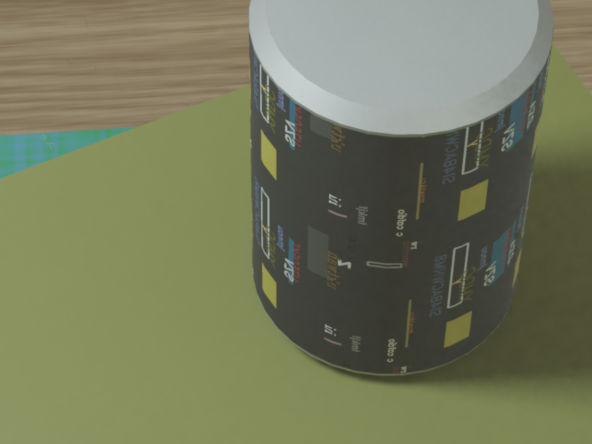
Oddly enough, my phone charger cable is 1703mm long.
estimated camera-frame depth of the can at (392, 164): 516mm
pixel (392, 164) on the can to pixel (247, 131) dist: 135mm
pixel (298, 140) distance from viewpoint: 524mm
